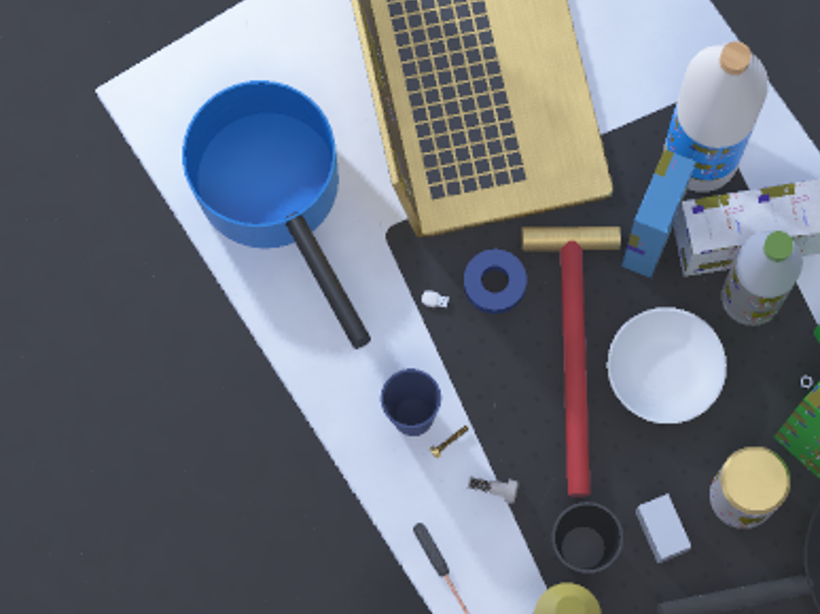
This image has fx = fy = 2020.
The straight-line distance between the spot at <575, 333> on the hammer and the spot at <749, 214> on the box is 0.23 metres.
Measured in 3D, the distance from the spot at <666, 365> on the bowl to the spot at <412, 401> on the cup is 0.29 metres.
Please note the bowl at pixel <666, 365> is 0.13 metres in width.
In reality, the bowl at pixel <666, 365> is 0.13 metres wide.
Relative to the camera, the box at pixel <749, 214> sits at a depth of 2.22 metres.
